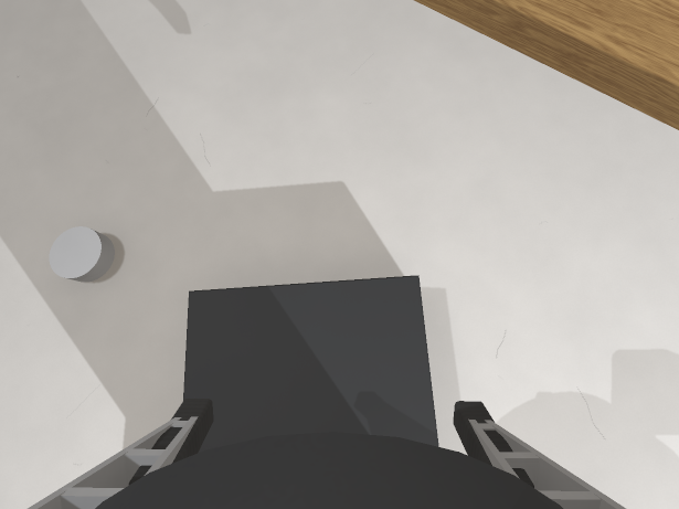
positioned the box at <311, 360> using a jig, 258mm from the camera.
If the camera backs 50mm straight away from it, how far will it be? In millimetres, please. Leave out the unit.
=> 308
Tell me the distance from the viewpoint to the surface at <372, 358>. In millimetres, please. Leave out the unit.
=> 256
